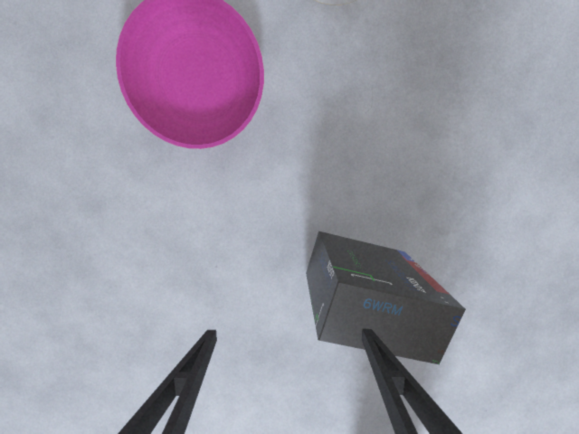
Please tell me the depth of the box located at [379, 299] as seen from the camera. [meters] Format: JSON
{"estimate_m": 0.171}
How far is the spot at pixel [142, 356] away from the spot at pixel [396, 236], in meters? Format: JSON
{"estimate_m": 0.272}
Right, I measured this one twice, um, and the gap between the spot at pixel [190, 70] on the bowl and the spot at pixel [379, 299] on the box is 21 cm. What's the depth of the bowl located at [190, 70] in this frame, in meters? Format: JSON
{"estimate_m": 0.217}
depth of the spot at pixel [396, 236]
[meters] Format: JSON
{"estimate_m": 0.263}
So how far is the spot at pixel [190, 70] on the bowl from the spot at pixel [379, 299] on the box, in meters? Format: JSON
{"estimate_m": 0.21}
